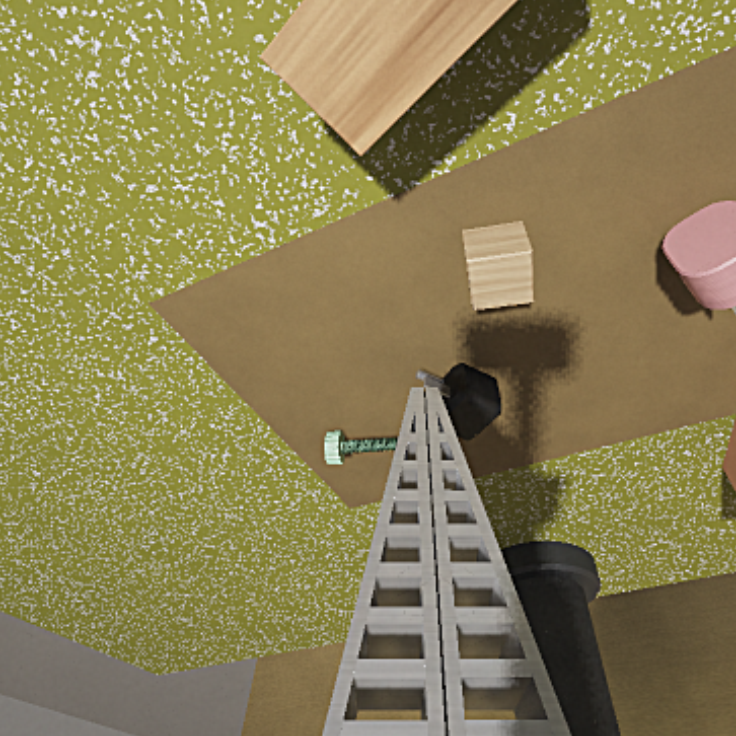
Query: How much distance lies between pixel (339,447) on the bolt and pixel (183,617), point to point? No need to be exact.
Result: Going straight from pixel (339,447) on the bolt to pixel (183,617) covers 34 cm.
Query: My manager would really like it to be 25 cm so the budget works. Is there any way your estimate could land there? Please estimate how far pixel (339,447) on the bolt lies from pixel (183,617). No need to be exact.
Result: The vector from pixel (339,447) on the bolt to pixel (183,617) has a length of 34 cm.
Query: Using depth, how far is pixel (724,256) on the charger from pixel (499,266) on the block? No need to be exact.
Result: A string stretched from pixel (724,256) on the charger to pixel (499,266) on the block would measure 8 cm.
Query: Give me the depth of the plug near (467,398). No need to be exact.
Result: The plug near (467,398) has a depth from the camera of 24 cm.
